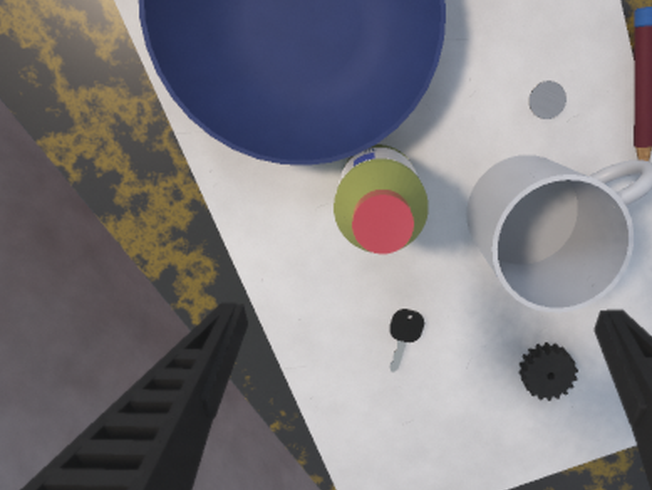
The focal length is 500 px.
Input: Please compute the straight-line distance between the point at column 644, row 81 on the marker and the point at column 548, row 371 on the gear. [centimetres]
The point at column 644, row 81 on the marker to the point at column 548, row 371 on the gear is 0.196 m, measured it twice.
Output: 19.6cm
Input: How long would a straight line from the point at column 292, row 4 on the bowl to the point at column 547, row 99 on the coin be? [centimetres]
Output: 16cm
